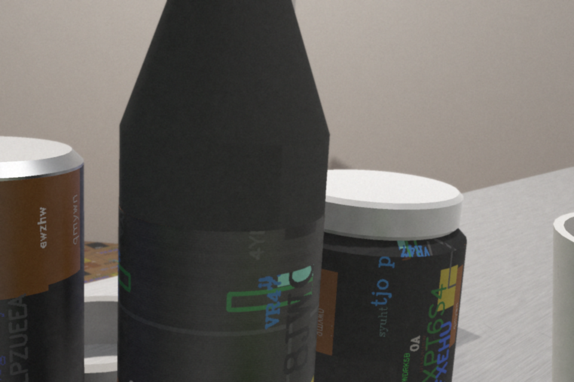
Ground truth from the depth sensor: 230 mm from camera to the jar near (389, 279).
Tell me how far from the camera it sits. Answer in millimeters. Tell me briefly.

It's 230 millimeters away.

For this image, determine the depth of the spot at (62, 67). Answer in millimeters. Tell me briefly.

The camera is 2618 millimeters from the spot at (62, 67).

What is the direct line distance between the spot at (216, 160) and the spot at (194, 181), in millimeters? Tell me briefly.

Straight line: 7 millimeters.

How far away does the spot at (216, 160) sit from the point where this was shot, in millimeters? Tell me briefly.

The depth is 149 millimeters.

